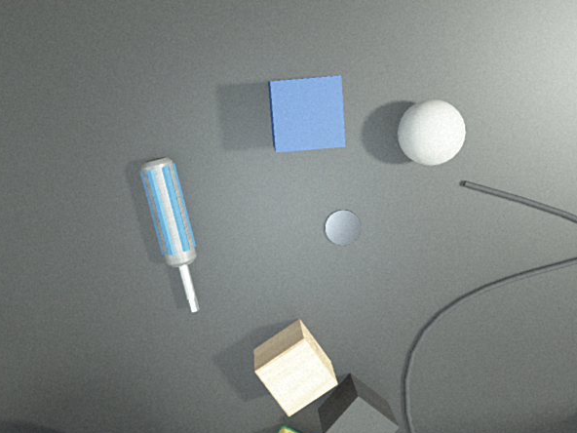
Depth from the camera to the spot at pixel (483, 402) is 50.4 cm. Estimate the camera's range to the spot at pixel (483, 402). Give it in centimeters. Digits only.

50.4

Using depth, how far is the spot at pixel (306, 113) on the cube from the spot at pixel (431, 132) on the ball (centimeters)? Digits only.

7.9

